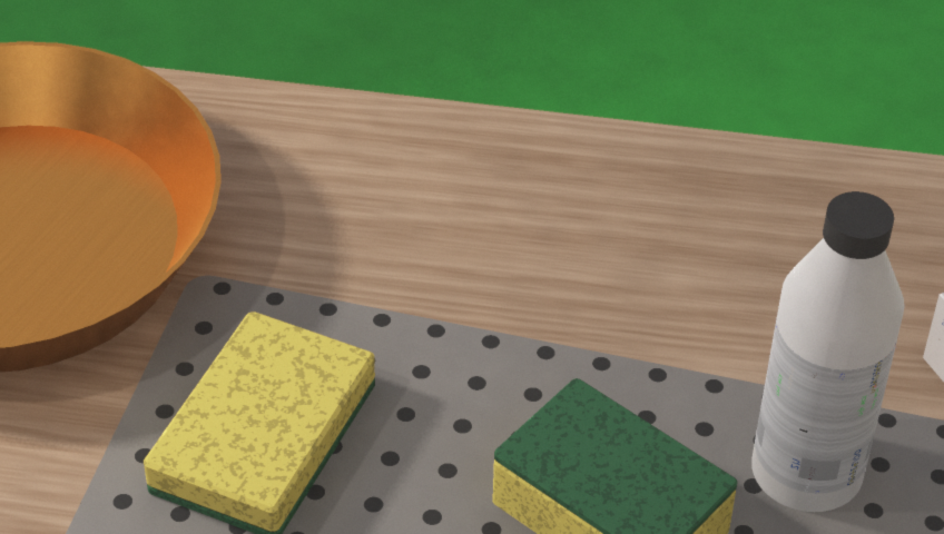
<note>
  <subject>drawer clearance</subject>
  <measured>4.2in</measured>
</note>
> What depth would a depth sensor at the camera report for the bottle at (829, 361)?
37.8in
